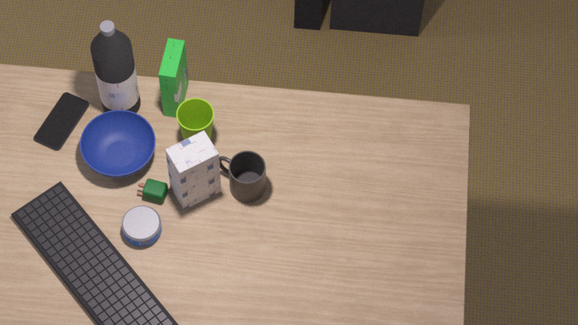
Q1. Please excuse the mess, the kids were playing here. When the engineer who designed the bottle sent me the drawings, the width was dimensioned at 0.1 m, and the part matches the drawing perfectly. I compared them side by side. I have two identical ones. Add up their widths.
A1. 0.2 m

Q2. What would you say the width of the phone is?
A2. approximately 0.08 m

